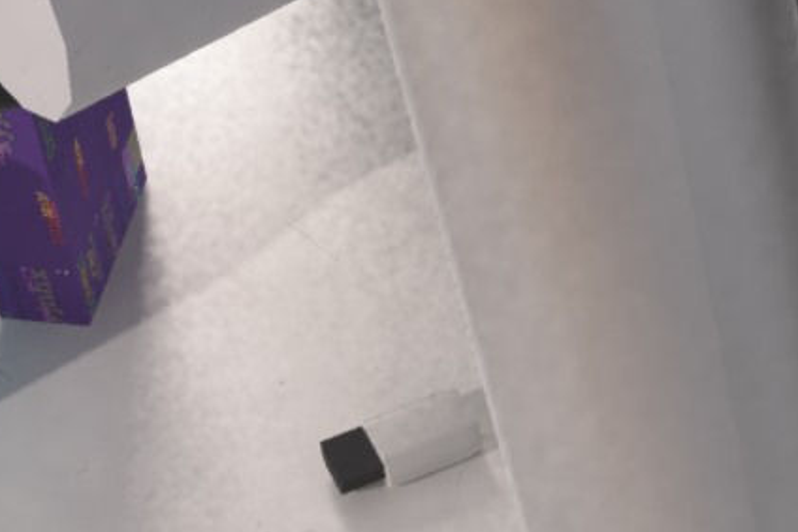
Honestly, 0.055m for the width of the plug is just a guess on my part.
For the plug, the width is 0.029m.
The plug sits 0.886m from the camera.
